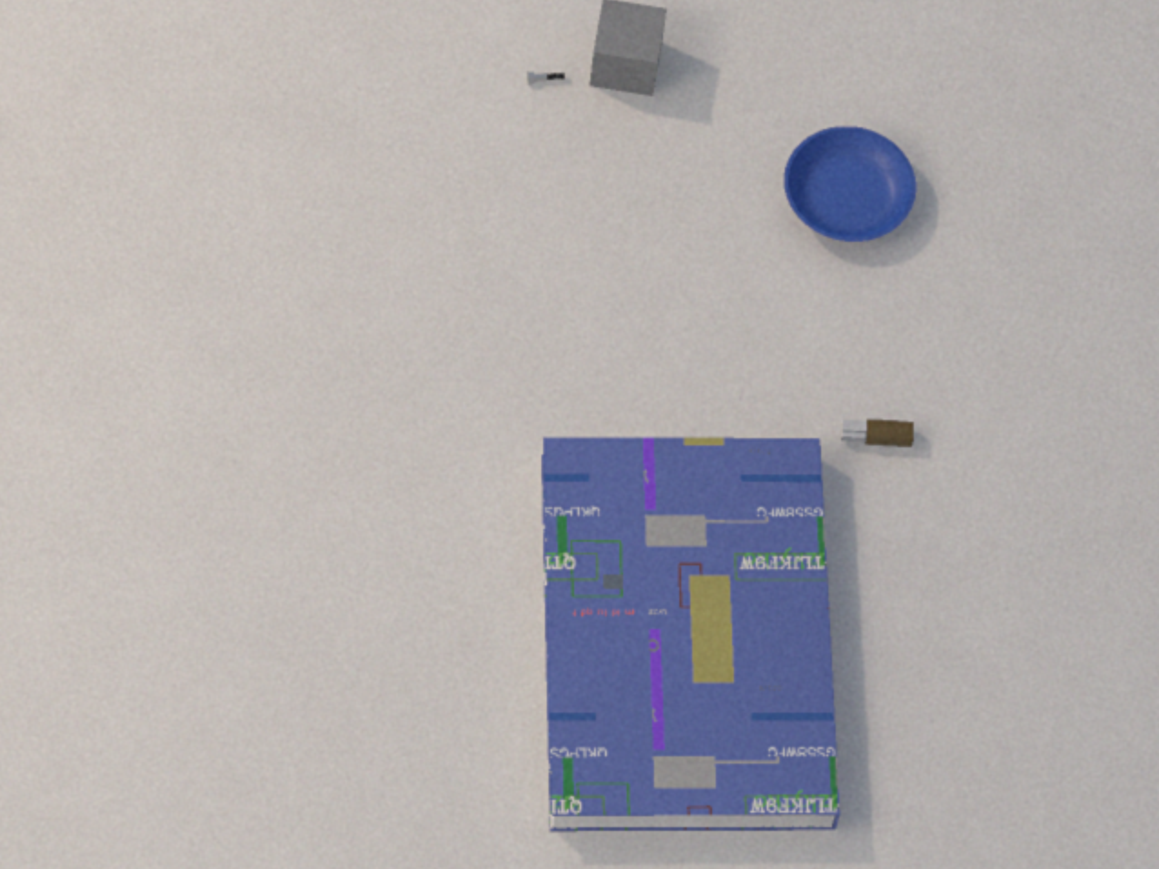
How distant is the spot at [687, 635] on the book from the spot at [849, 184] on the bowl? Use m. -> It comes to 0.34 m.
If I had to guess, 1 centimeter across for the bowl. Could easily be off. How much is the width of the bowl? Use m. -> Approximately 0.08 m.
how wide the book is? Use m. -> It measures about 0.17 m.
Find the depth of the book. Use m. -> The book sits about 2.82 m away.
